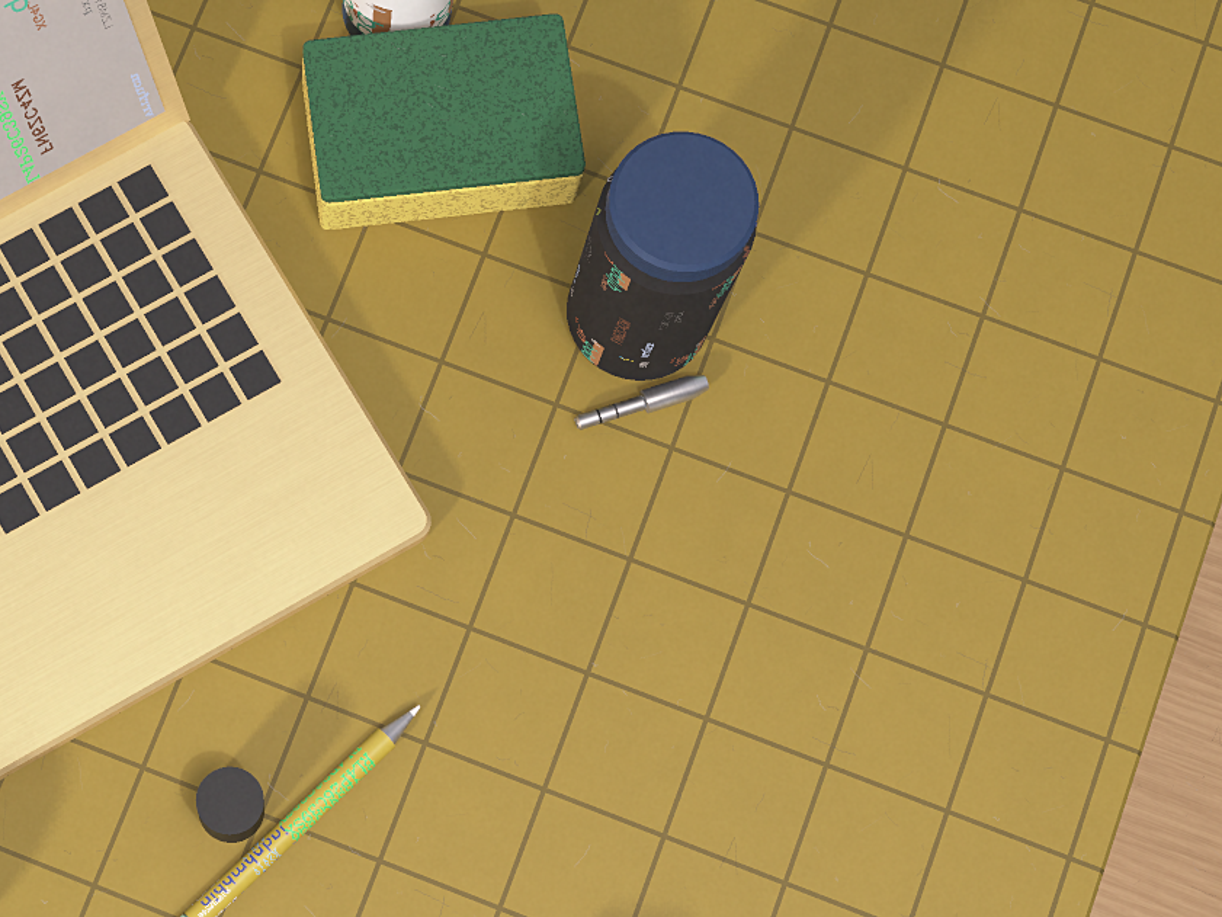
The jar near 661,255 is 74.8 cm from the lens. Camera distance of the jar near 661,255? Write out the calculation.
Depth = 74.8 cm (given)
So the depth is 74.8 cm.
